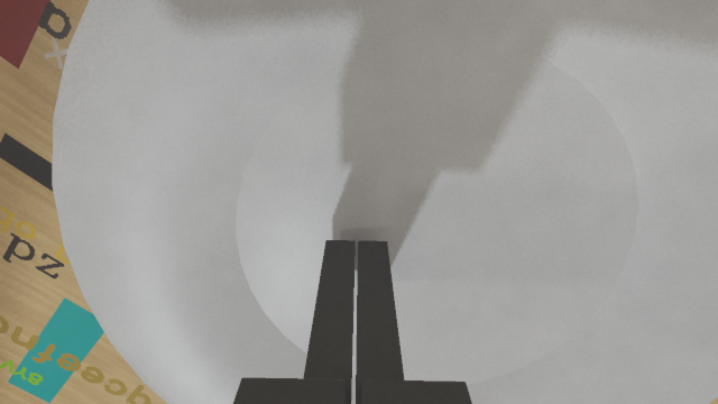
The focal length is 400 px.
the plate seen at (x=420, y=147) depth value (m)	0.12
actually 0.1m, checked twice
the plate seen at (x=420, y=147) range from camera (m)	0.1
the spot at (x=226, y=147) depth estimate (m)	0.1
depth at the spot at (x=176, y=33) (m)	0.08
